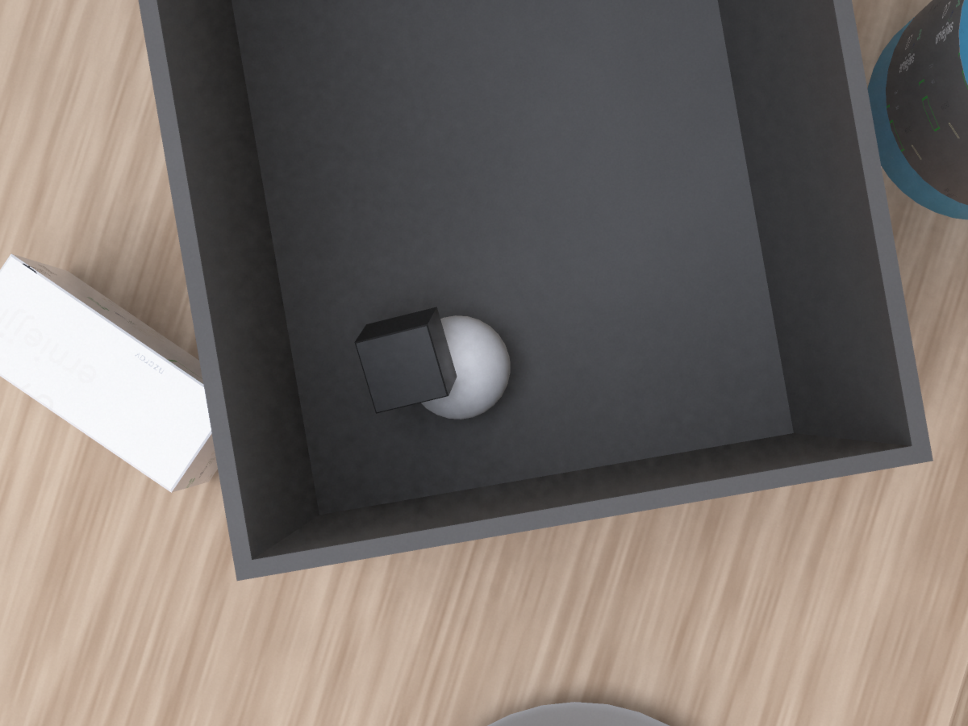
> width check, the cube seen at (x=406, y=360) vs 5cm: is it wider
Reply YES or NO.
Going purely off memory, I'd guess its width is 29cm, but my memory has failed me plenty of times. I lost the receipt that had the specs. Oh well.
NO
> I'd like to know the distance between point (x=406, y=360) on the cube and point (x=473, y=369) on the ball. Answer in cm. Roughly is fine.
4cm
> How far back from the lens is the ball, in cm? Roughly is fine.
Looks like 73cm.
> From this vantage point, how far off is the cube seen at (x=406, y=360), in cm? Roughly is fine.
I'd estimate 70cm.
